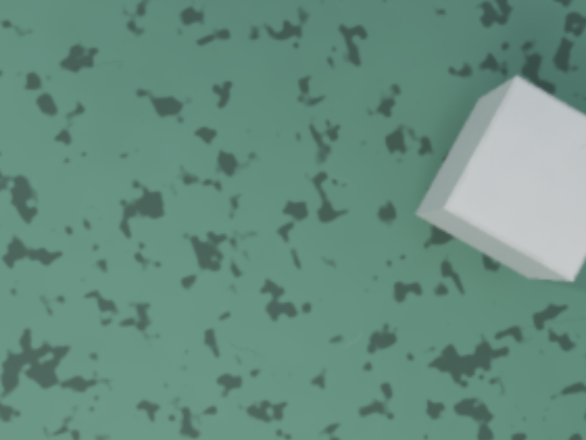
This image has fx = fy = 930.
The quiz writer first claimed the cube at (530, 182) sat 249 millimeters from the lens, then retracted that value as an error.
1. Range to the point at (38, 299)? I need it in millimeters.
295 millimeters
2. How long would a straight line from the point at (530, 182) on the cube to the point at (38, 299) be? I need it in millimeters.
156 millimeters
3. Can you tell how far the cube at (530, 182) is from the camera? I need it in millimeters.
264 millimeters
